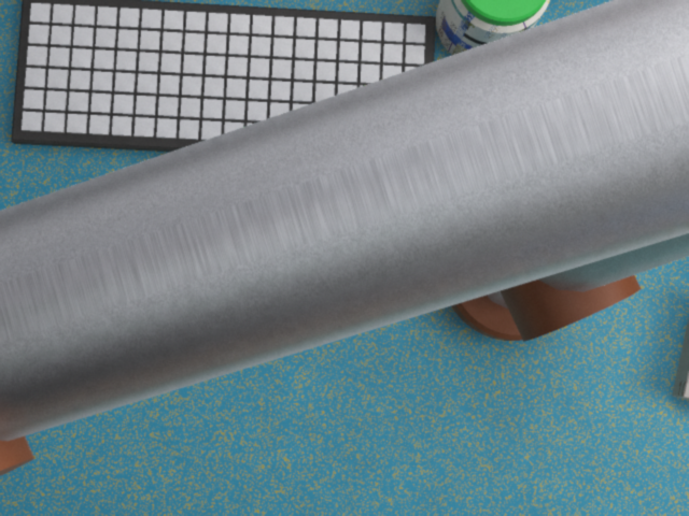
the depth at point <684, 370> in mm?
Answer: 898 millimeters
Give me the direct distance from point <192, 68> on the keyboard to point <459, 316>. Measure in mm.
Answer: 312 millimeters
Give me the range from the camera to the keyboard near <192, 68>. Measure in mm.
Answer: 910 millimeters
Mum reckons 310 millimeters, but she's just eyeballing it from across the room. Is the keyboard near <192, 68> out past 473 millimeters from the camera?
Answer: yes
